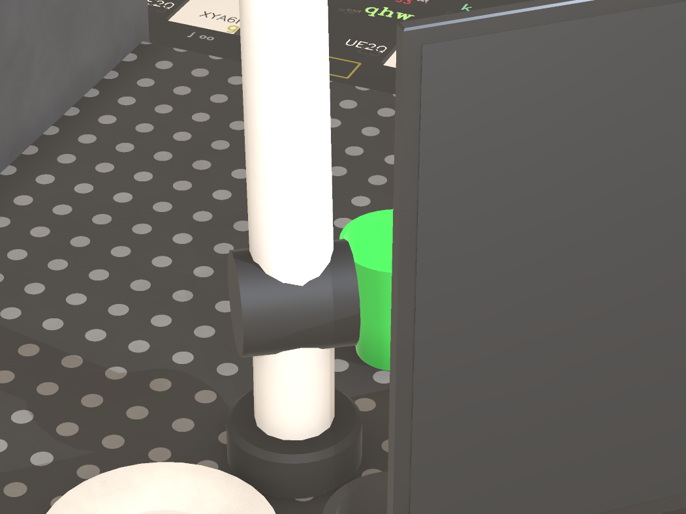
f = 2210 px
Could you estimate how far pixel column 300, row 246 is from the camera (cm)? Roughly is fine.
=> I'd say 129 centimeters.
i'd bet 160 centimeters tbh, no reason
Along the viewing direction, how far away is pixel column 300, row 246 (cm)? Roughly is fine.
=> Around 129 centimeters.
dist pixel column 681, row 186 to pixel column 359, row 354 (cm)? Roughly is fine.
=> My estimate is 46 centimeters.
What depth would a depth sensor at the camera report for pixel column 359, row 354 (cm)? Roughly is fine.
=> Around 149 centimeters.
